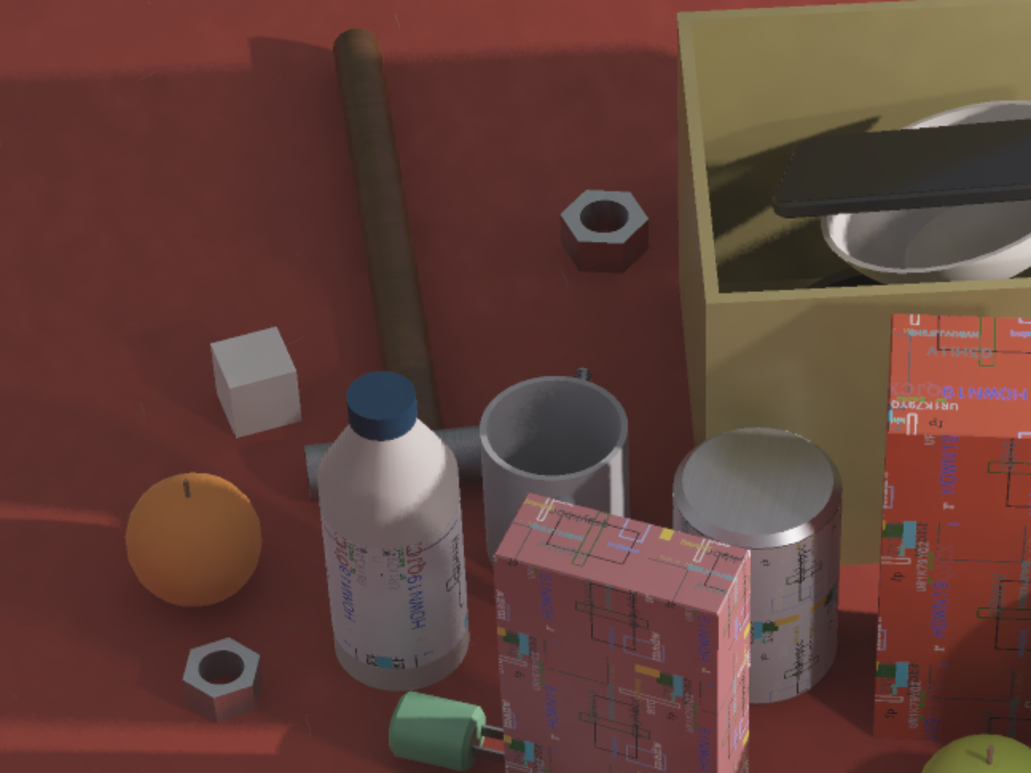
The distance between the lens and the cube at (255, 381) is 1.9 metres.
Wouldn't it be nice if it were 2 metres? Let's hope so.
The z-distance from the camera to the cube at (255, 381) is 1.9 metres.
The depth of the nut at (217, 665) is 1.8 metres.
